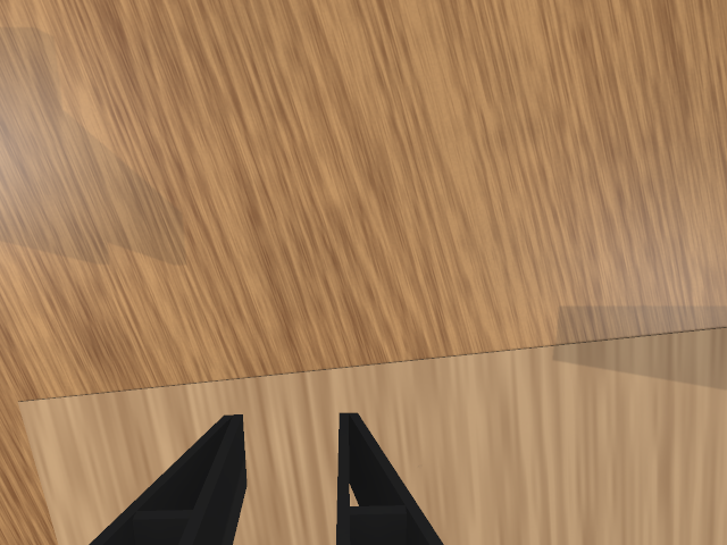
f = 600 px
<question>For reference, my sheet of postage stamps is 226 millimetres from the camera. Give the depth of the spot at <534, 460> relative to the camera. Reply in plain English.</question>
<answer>Looks like 190 millimetres.</answer>
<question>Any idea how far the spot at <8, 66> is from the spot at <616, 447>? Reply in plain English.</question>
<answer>About 210 millimetres apart.</answer>
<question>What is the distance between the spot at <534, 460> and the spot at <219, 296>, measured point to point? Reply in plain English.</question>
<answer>It's about 111 millimetres.</answer>
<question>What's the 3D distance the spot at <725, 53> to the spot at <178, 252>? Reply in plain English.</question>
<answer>About 161 millimetres apart.</answer>
